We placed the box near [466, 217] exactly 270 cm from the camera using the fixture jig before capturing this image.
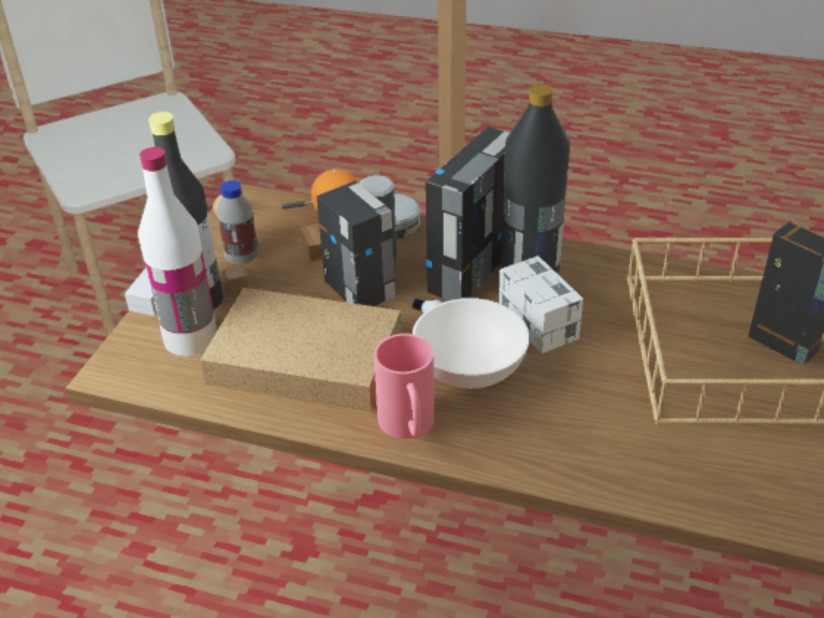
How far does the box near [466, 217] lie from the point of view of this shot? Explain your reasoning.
Depth = 270.0 cm (as stated)
No estimate is needed, so the answer is 270.0 cm.
